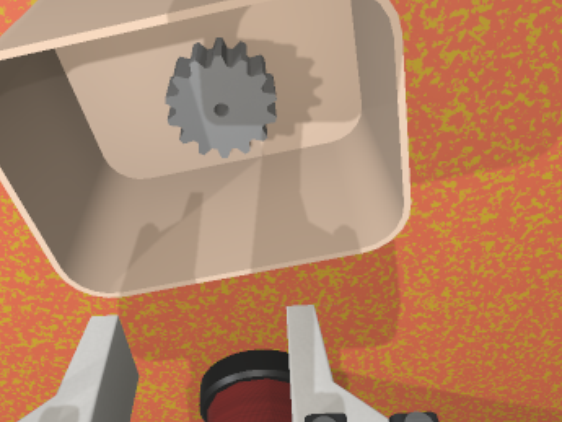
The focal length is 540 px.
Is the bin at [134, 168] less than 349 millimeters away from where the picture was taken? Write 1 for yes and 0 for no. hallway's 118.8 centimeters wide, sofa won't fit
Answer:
1
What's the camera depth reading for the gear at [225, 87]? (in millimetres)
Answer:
233 millimeters, roughly.
